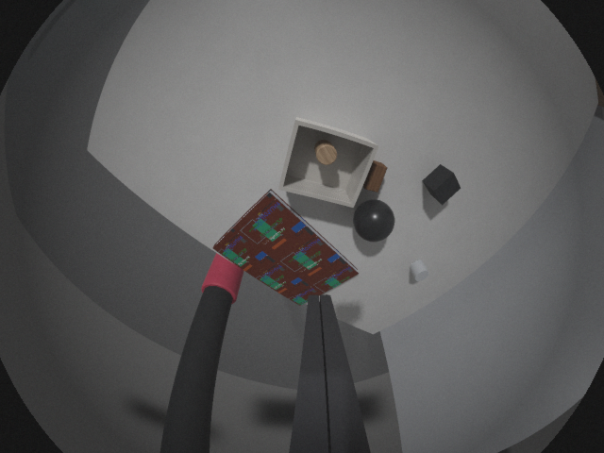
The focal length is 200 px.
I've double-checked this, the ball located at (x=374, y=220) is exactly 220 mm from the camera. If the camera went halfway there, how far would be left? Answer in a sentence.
Going by the figure you gave, it's 110 mm.
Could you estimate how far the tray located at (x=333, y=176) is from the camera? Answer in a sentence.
That's 239 mm.
